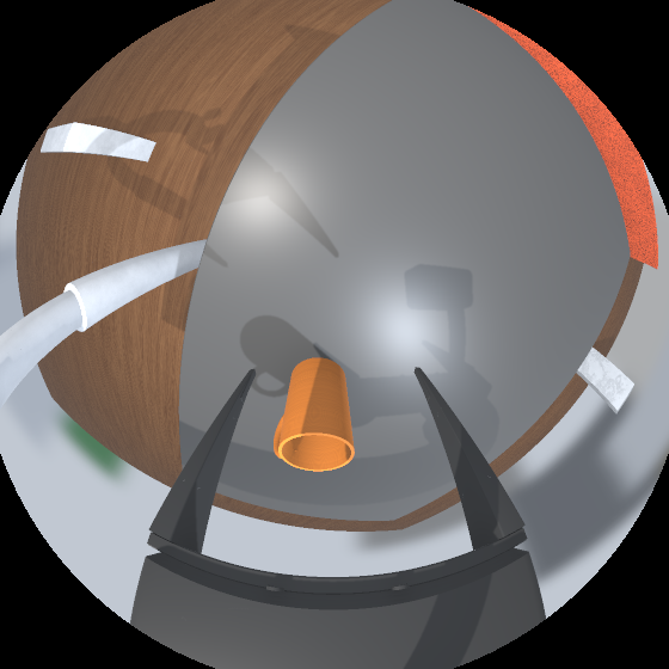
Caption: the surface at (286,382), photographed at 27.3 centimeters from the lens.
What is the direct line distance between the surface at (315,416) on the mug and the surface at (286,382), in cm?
10.7
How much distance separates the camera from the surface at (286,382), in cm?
27.3
